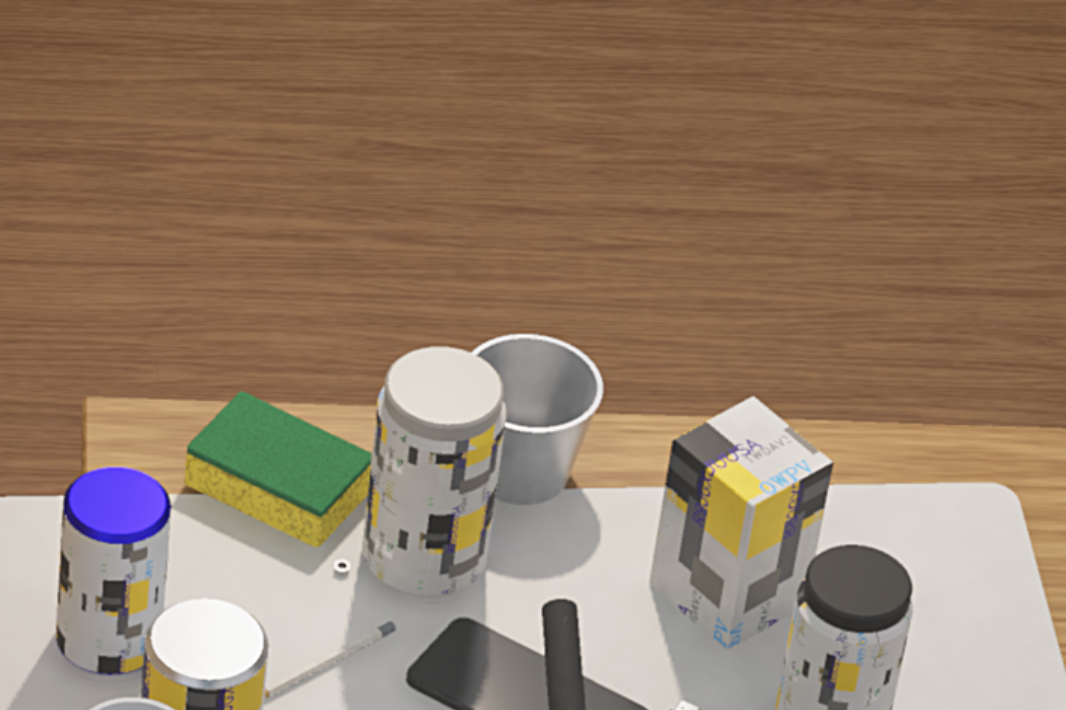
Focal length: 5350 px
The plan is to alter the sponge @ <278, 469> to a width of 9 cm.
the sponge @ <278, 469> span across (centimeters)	7
